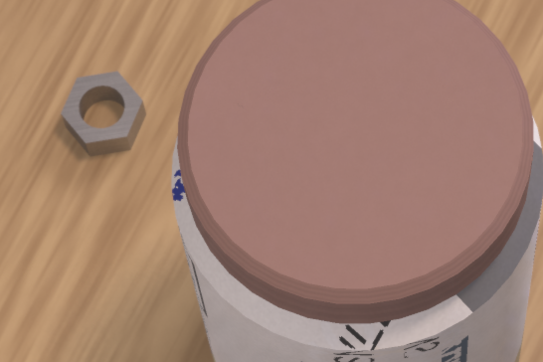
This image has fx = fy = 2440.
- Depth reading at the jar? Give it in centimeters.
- 41.1 cm
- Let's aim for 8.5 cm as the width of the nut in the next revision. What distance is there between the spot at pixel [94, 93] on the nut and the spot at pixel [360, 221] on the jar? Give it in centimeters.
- 14.8 cm
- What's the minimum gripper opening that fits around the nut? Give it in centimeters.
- 1.8 cm
